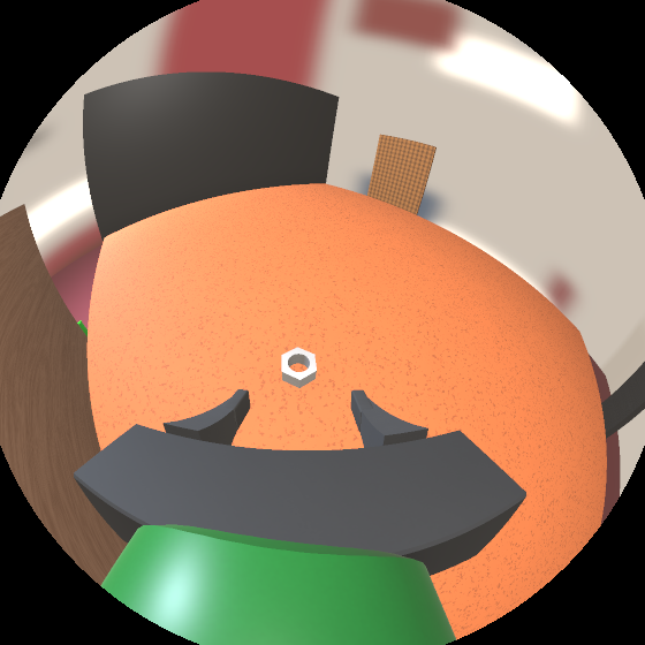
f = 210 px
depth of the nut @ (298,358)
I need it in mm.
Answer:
210
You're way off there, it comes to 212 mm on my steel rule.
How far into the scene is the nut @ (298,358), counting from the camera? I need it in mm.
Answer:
212
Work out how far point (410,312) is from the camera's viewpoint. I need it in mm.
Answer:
301
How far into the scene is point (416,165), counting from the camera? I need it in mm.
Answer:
1725
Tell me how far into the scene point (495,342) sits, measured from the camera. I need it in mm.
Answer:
282
